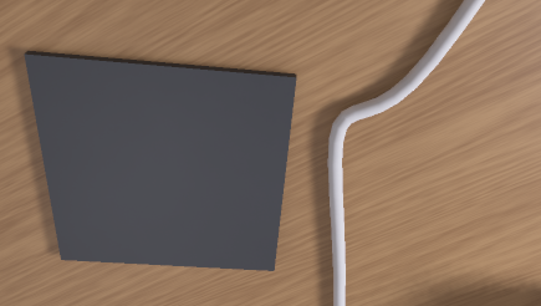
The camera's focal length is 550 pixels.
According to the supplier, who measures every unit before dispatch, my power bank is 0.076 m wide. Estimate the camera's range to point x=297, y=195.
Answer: Relative to the camera, point x=297, y=195 sits at a depth of 0.213 m.
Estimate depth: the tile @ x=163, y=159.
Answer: The tile @ x=163, y=159 is at a depth of 0.201 m.
